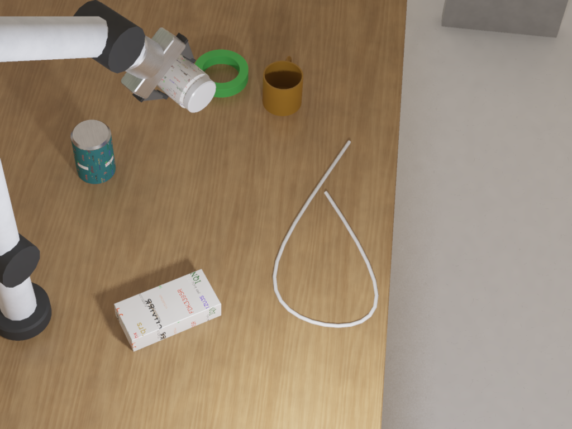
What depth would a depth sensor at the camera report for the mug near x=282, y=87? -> 2.32m
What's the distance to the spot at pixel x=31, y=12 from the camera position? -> 2.43m
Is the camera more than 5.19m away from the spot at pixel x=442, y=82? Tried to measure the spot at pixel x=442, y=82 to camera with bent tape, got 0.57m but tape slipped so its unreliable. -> No
